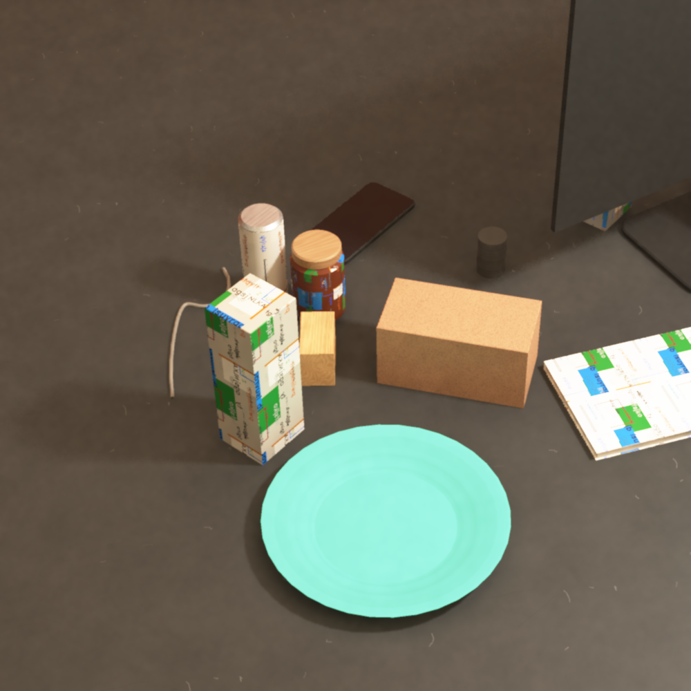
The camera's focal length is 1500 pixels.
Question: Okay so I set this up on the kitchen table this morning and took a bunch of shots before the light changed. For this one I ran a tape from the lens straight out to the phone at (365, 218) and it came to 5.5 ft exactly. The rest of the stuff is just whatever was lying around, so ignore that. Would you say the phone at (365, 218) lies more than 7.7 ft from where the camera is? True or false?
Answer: false

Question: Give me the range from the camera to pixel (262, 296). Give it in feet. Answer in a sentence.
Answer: That's 4.4 ft.

